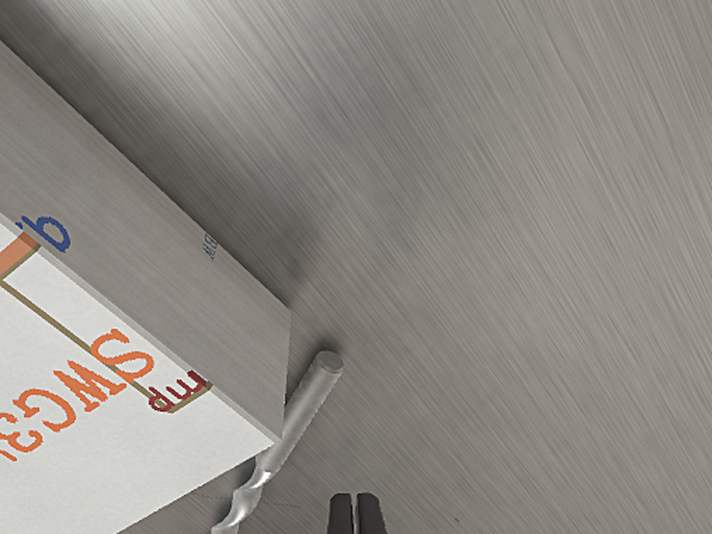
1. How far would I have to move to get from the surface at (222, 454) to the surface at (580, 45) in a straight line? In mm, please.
92 millimeters or so.
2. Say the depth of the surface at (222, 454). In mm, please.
About 124 millimeters from the camera.
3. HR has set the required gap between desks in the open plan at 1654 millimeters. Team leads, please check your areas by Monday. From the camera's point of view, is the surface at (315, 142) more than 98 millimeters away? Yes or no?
Yes.
